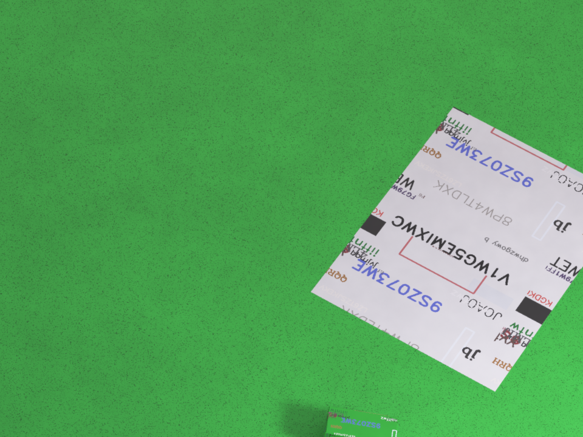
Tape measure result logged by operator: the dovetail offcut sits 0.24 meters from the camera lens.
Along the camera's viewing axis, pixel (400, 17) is 3.51 meters out.
